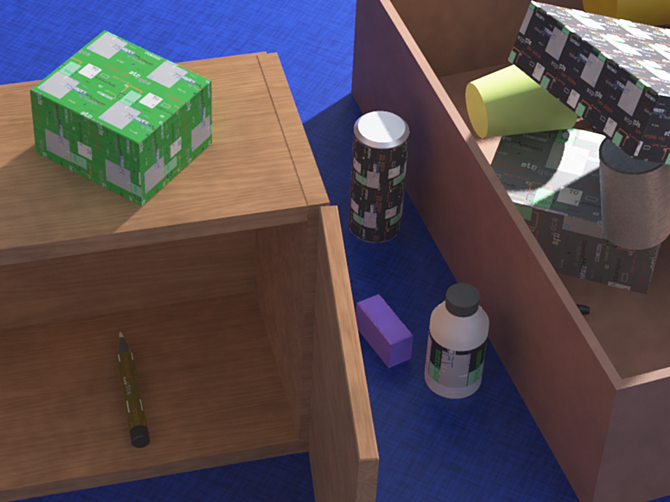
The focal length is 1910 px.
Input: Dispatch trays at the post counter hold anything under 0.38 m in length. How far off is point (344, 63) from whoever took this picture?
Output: Approx. 2.09 m.
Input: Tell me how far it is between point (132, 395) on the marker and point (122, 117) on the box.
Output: Approx. 0.34 m.
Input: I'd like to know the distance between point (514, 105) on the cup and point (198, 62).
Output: Approx. 0.38 m.
